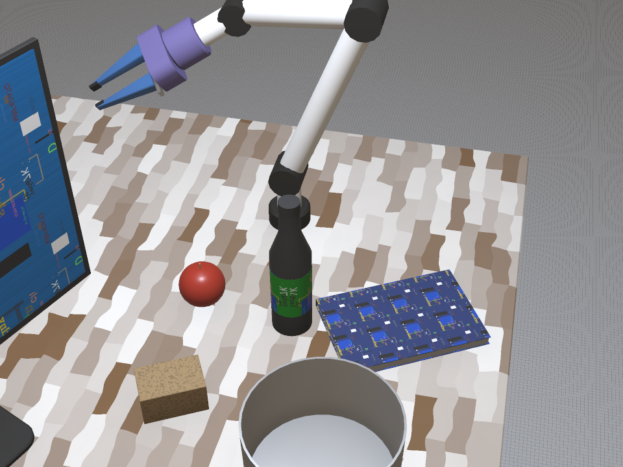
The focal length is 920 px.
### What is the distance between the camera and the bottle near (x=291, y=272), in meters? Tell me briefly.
Its depth is about 1.26 metres.

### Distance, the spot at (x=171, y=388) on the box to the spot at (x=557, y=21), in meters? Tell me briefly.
About 2.8 metres.

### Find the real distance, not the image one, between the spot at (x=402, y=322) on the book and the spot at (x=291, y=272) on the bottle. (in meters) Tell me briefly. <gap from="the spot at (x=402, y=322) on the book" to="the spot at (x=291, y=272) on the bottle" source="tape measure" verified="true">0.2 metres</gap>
Straight line: 0.2 metres.

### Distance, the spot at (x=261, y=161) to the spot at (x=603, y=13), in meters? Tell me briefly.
2.44 metres

